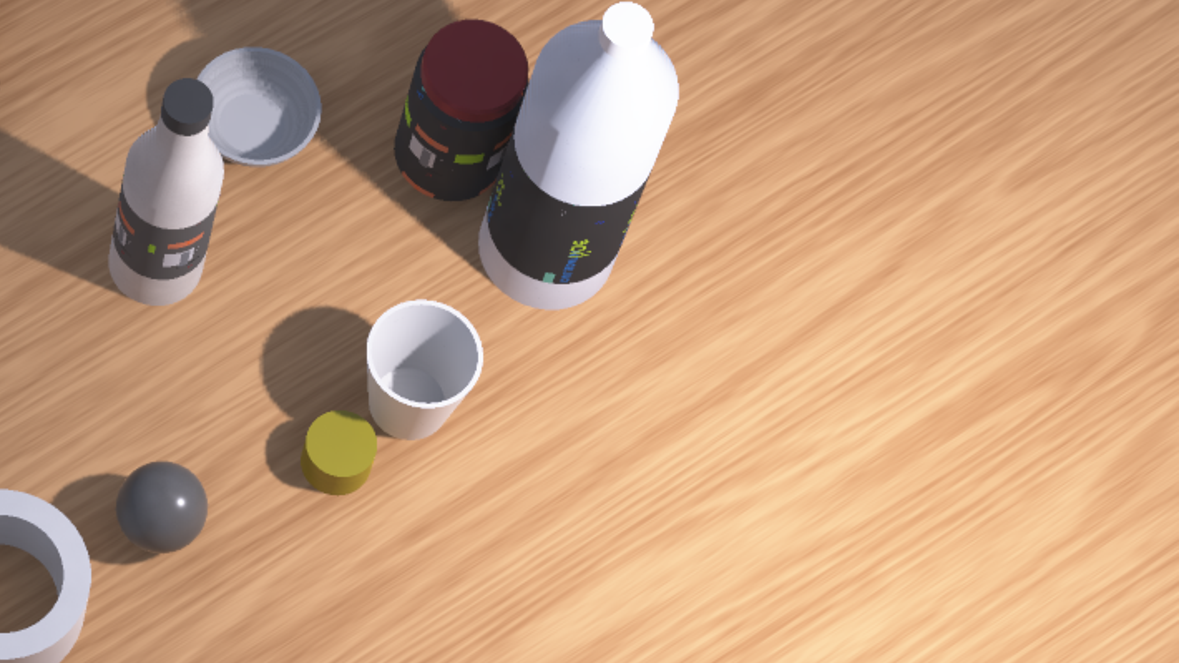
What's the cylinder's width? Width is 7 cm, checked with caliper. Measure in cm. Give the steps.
Actual span ≈ 7.0 cm (your figure)
Answer: 7.0 cm
